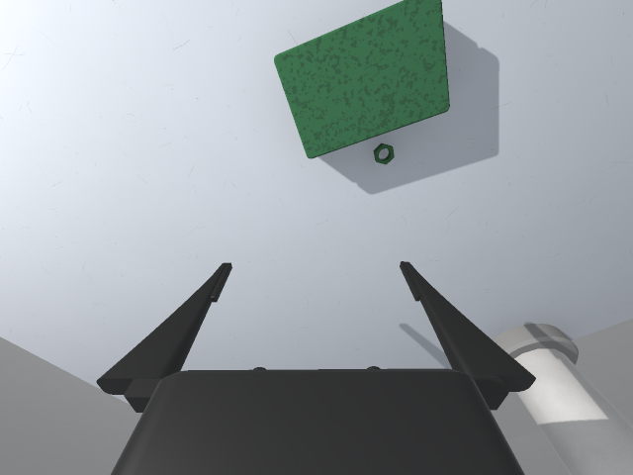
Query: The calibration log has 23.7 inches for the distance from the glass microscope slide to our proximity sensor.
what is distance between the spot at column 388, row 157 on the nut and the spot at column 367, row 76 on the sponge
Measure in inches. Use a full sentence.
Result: The spot at column 388, row 157 on the nut and the spot at column 367, row 76 on the sponge are 2.3 inches apart.
